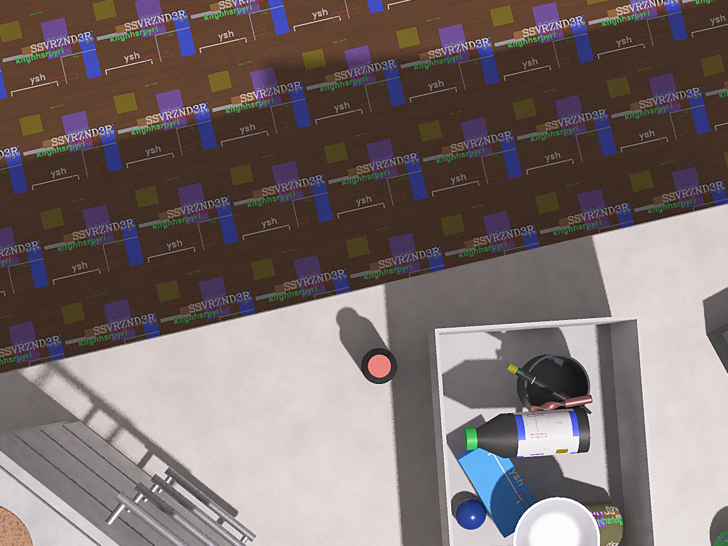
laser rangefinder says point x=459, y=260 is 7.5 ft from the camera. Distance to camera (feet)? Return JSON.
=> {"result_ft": 7.5}
